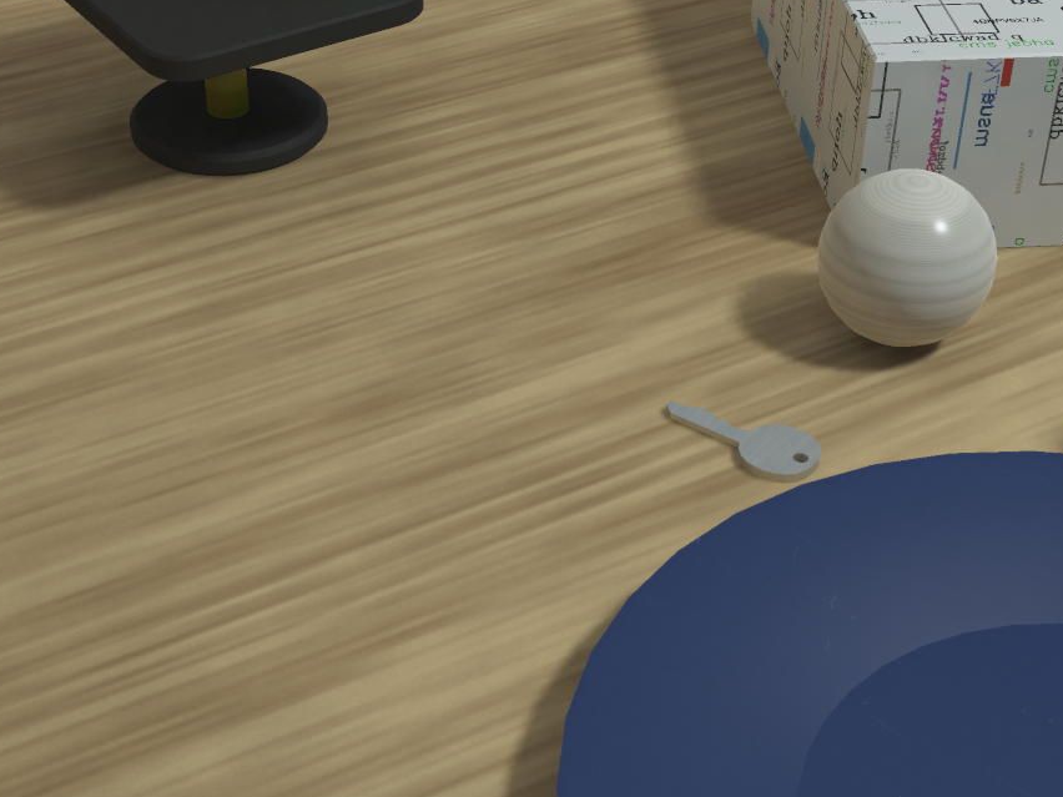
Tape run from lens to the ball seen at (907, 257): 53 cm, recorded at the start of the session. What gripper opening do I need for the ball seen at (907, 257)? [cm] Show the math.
Distance = 53.0 cm (given)
Edge pixels: (817, 257), (996, 257)
Span in pixels = 996 - 817 = 179 px
Focal length ≈ 1960 px
True span = distance × span in pixels / focal length = 53.0 × 179 / 1960 = 4.8 cm
